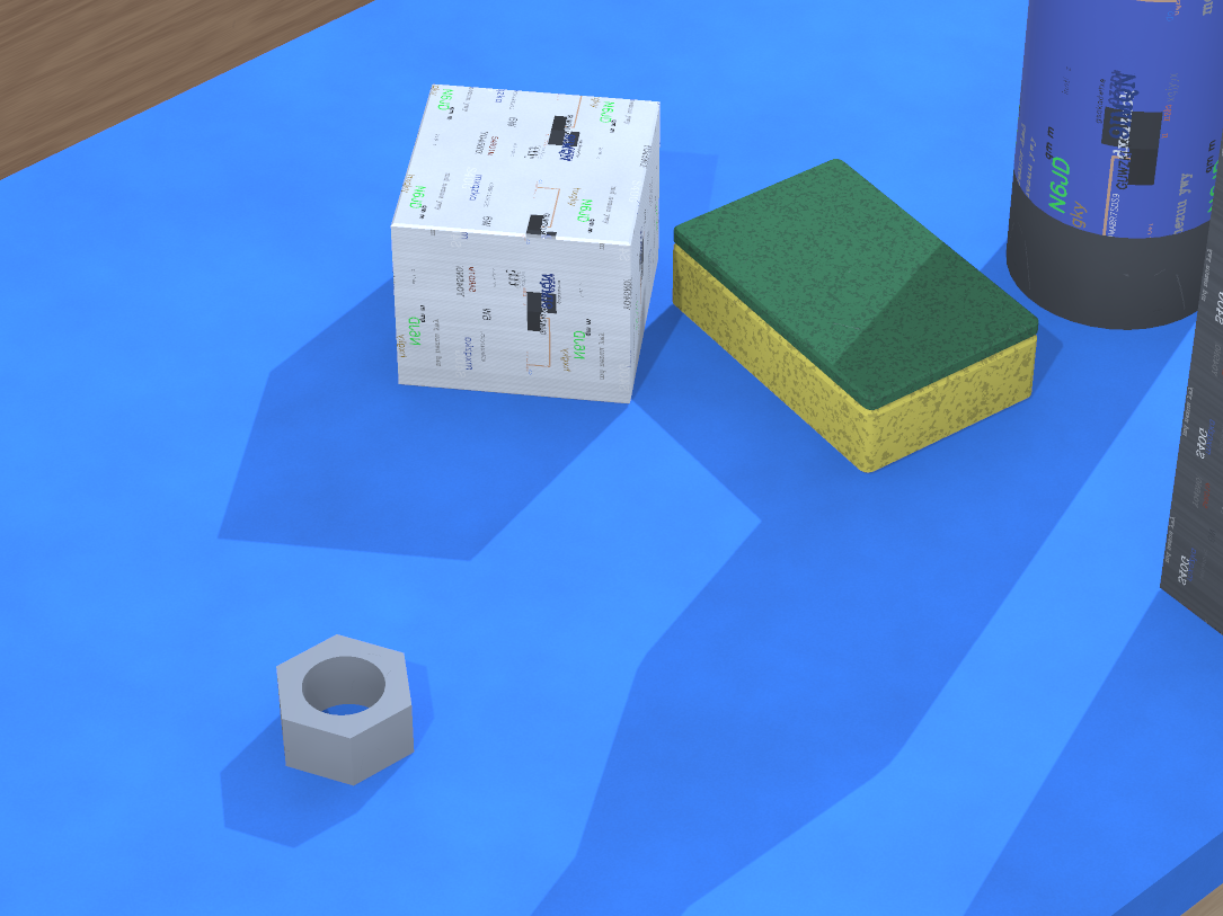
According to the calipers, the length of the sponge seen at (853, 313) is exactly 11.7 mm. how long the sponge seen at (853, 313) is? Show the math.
11.7 mm can't be right, so I'll go by the picture.
Distance from the camera ≈ 120.4 cm
Edge pixels: (732, 201), (978, 420)
Size in pixels = √((978 - 732)² + (420 - 201)²) = 329 px
Focal length ≈ 3570 px
Actual size = distance from the camera × size in pixels / focal length = 120.4 × 329 / 3570 = 11.1 cm
